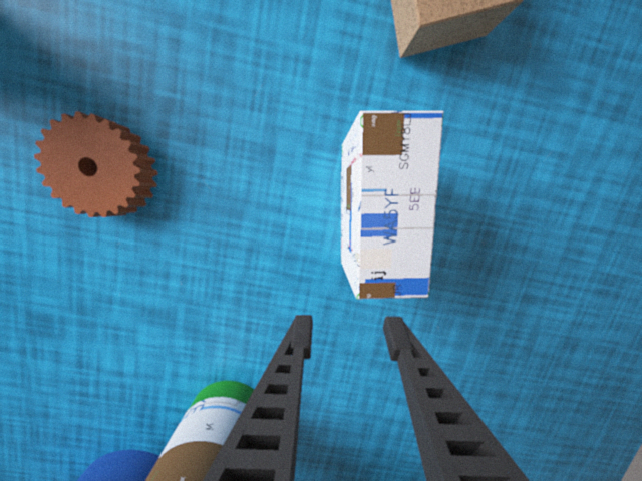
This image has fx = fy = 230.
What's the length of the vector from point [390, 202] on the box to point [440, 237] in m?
Approximately 0.087m
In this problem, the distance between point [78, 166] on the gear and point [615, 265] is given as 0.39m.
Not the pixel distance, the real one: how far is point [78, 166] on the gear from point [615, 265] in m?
0.39m
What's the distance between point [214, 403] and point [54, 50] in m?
Approximately 0.256m
